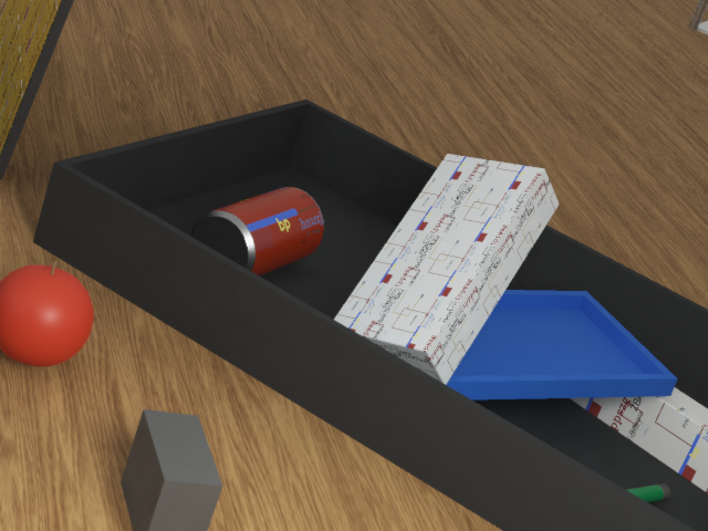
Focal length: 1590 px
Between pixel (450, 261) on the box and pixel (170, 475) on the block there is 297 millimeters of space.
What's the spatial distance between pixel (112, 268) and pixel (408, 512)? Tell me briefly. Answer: 282 millimeters
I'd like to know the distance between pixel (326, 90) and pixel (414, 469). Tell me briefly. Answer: 710 millimeters
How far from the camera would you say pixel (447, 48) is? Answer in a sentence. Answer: The depth is 1945 millimeters.
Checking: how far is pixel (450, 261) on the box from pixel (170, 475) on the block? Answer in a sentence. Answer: You said it's 297 millimeters.
